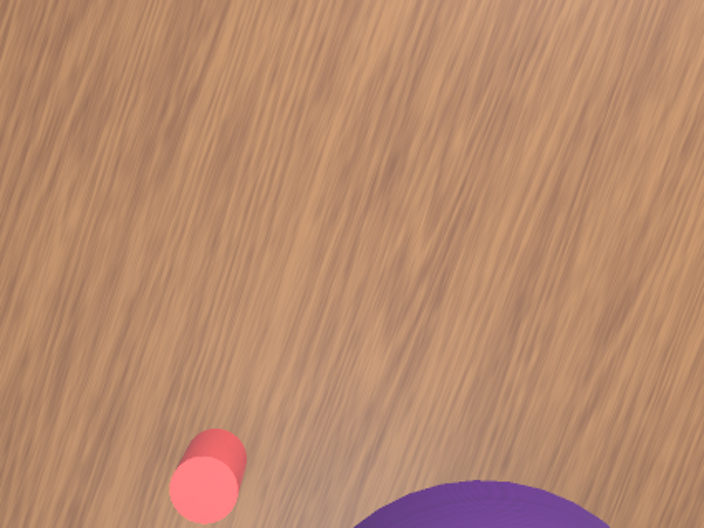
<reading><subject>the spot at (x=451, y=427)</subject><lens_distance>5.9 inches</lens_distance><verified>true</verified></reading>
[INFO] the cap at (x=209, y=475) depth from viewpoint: 5.2 inches
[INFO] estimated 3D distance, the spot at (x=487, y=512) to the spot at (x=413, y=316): 1.5 inches
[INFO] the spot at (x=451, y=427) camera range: 5.9 inches
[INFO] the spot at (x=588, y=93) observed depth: 5.7 inches
